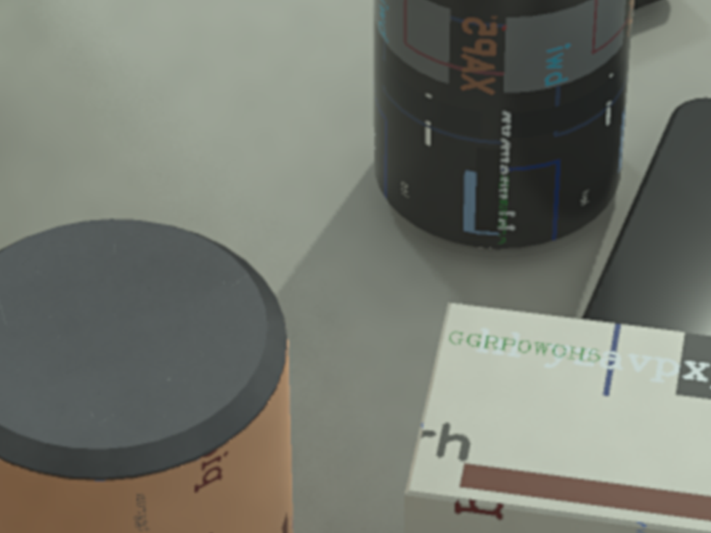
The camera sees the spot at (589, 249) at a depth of 82 cm.
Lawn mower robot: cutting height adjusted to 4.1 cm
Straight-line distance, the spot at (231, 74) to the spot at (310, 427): 13 cm.
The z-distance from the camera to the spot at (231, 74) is 87 cm.
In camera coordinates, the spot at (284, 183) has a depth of 84 cm.
